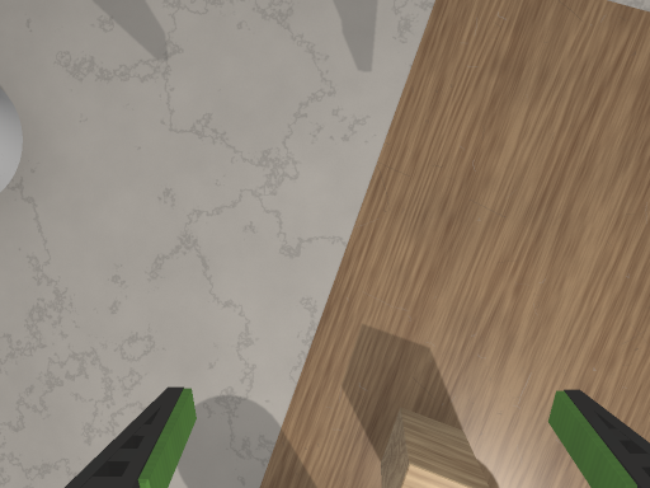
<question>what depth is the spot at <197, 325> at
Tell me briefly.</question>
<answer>Looks like 25.2 centimetres.</answer>
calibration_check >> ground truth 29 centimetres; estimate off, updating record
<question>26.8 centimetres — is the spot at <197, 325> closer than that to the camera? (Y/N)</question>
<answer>N.</answer>
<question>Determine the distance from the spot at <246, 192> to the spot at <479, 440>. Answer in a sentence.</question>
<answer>It comes to 23.8 centimetres.</answer>
